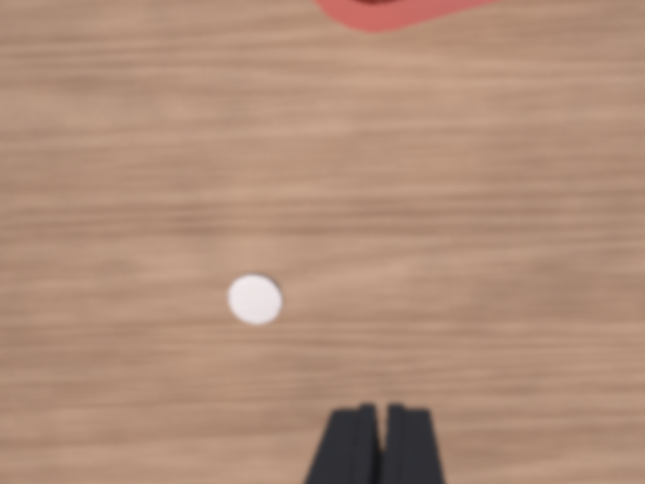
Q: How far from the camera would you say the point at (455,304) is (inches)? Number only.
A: 12.9
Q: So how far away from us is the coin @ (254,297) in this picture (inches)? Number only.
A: 13.3
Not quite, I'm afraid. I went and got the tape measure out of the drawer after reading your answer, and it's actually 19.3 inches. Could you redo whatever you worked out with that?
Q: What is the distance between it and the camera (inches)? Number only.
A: 19.3
